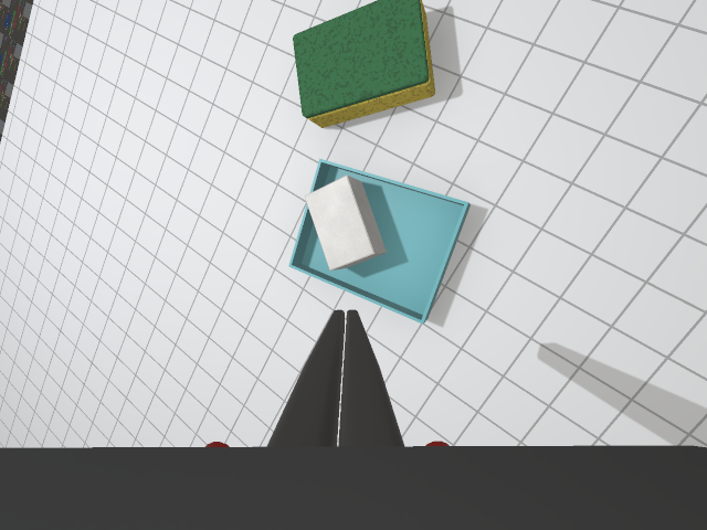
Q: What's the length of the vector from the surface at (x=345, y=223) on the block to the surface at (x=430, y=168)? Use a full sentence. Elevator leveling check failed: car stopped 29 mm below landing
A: The 3D distance between the surface at (x=345, y=223) on the block and the surface at (x=430, y=168) comes to 76 mm.
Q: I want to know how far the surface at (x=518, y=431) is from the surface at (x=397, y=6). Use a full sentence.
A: Going straight from the surface at (x=518, y=431) to the surface at (x=397, y=6) covers 302 mm.
